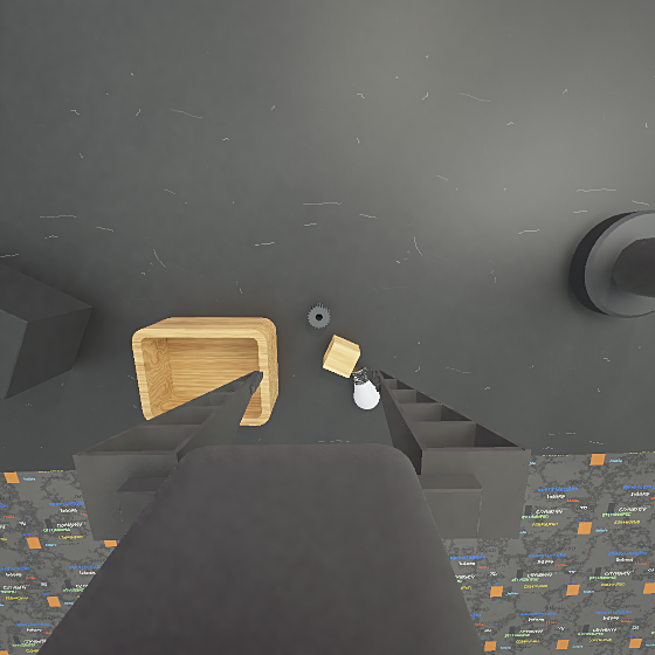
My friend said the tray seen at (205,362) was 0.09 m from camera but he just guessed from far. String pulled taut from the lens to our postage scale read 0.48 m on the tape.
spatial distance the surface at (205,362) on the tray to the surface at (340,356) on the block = 0.13 m
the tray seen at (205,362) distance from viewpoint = 0.3 m
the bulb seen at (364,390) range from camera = 0.29 m
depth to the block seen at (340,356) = 0.27 m
